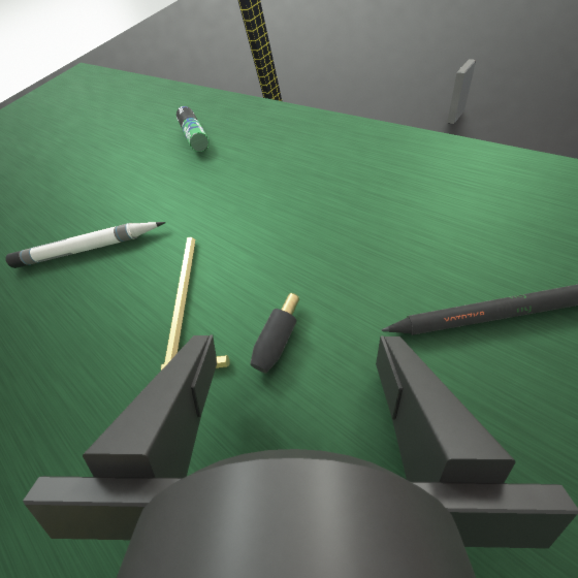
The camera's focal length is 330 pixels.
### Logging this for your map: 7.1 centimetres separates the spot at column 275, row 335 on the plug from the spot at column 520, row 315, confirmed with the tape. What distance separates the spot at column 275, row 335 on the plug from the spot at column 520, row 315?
7.1 centimetres

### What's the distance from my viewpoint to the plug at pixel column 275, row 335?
9.9 centimetres

